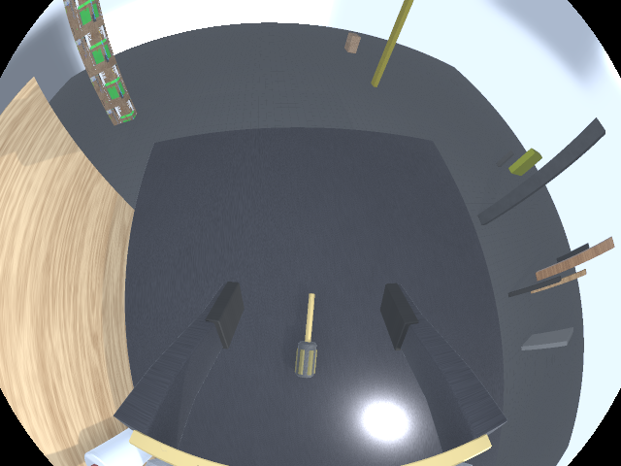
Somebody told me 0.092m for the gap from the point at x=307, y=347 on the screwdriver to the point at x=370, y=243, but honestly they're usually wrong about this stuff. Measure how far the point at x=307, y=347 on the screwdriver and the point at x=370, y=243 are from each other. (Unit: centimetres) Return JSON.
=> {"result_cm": 18.8}
